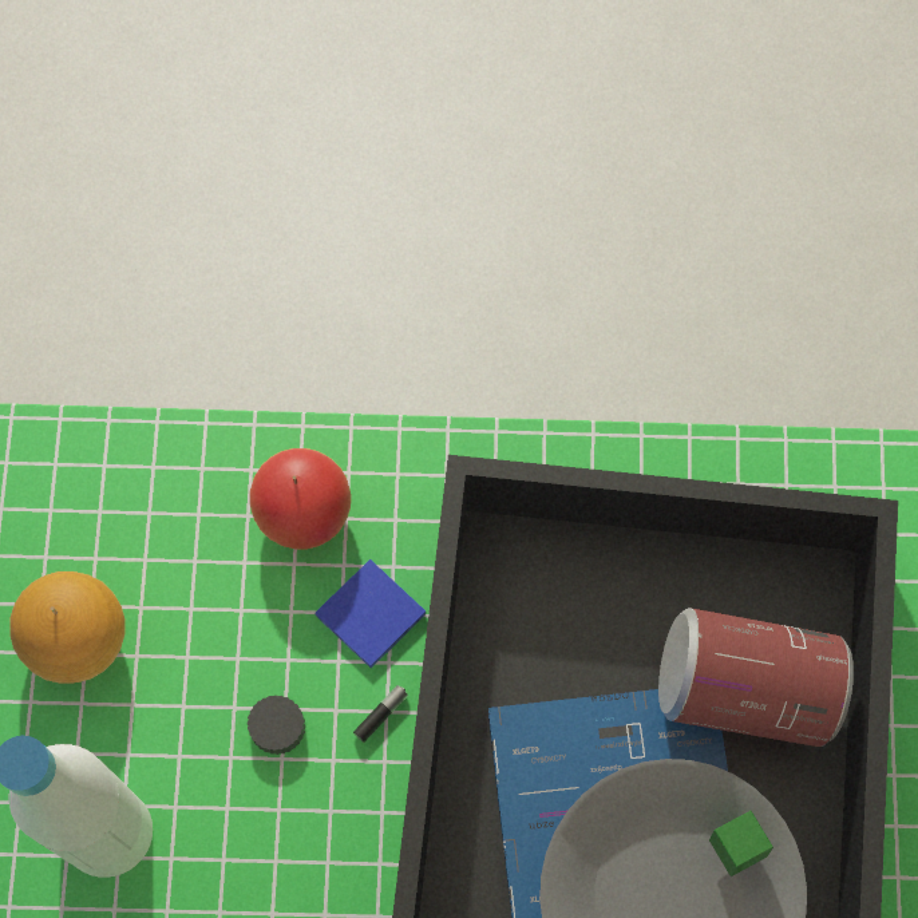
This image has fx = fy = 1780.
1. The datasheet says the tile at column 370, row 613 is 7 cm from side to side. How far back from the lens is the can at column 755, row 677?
142 cm
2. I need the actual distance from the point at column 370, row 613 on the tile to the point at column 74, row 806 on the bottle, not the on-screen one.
35 cm
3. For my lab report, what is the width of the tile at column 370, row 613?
7 cm
